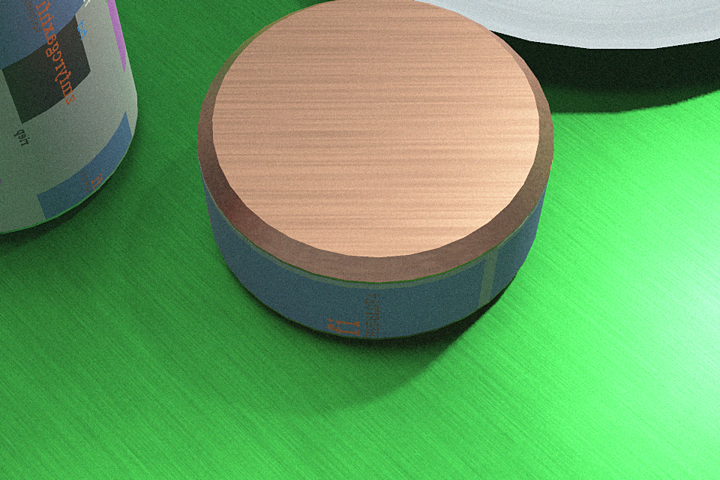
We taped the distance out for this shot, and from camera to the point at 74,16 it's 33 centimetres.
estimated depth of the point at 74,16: 33 centimetres
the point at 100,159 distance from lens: 37.6 centimetres
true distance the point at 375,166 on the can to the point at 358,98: 2.4 centimetres
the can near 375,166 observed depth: 34.3 centimetres
